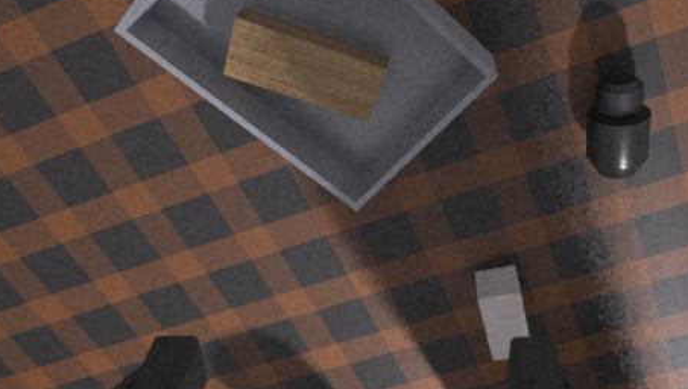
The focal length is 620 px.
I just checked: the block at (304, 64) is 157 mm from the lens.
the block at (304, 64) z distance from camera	157 mm.
